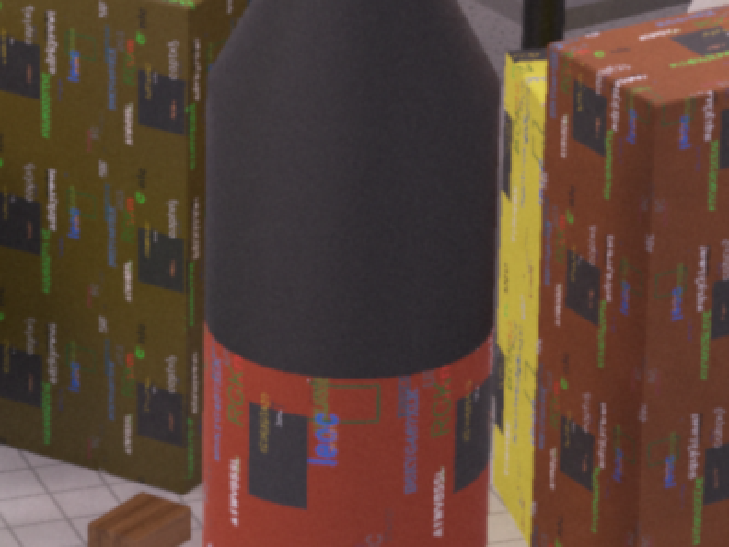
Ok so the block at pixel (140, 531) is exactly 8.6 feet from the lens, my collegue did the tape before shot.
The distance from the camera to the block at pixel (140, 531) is 8.6 feet.
